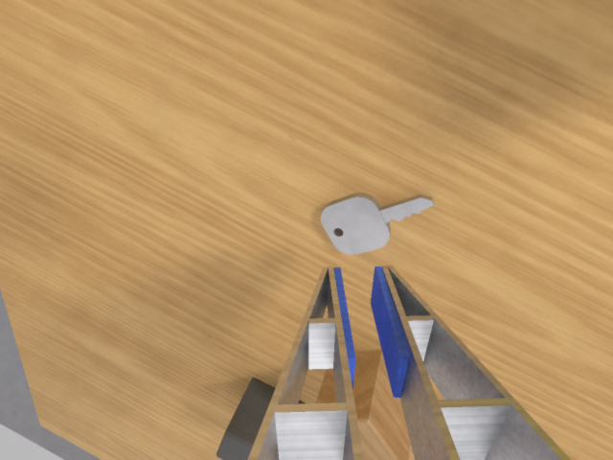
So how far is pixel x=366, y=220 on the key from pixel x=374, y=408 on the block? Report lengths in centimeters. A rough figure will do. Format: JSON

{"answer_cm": 8}

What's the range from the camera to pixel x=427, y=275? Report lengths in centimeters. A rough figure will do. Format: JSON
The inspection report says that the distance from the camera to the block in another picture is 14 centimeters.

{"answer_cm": 15}

